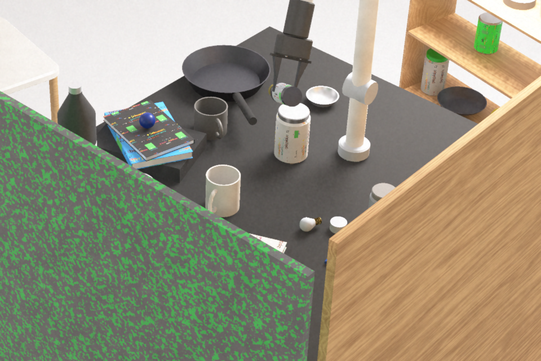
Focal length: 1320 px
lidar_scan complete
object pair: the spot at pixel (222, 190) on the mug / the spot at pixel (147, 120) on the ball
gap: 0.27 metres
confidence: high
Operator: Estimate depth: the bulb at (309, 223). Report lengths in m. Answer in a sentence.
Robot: In camera coordinates, the bulb at (309, 223) has a depth of 2.73 metres.
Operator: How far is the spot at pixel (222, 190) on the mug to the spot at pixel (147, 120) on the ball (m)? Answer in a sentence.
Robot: A string stretched from the spot at pixel (222, 190) on the mug to the spot at pixel (147, 120) on the ball would measure 0.27 metres.
